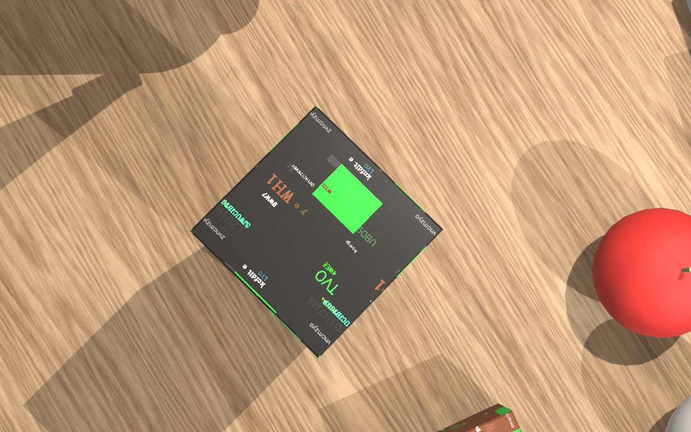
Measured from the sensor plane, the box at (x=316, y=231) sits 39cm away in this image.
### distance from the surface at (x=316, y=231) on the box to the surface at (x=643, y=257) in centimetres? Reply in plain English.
I get 23.7cm.

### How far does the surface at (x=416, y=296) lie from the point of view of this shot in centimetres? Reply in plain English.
That's 59.6cm.

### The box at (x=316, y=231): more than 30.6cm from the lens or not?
Yes

